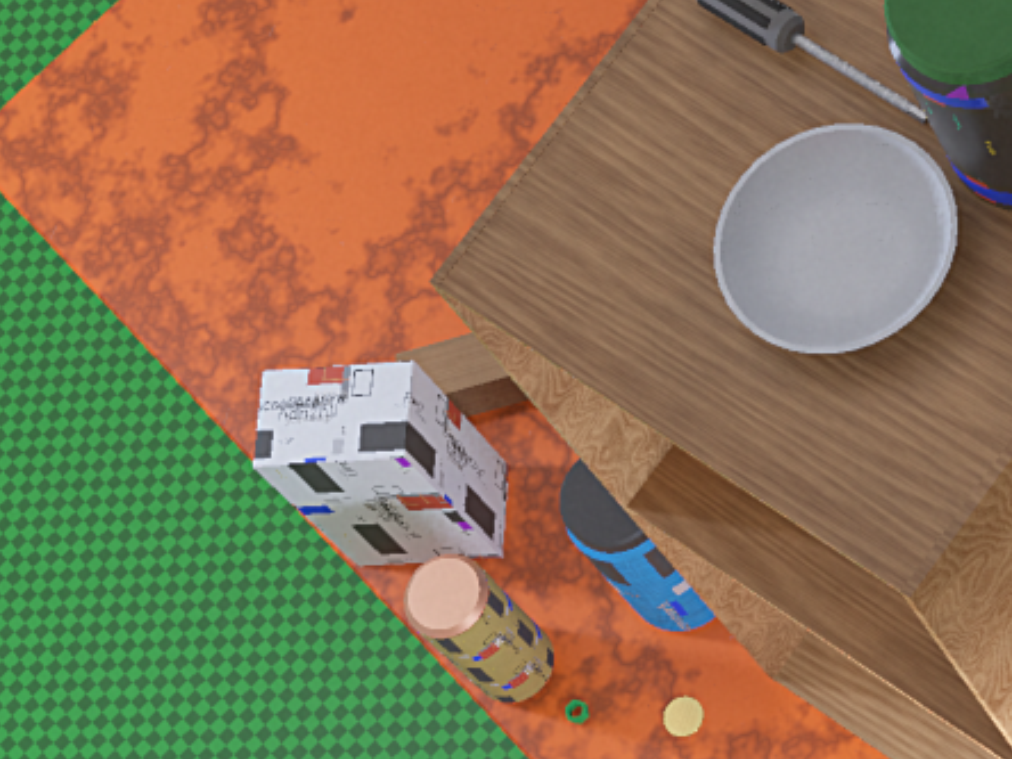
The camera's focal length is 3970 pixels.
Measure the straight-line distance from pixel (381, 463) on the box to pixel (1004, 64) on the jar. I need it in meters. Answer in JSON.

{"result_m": 0.78}

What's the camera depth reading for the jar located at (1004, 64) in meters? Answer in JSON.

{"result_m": 1.72}

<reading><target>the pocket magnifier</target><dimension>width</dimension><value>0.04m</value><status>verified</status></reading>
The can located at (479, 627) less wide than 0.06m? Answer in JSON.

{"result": true}

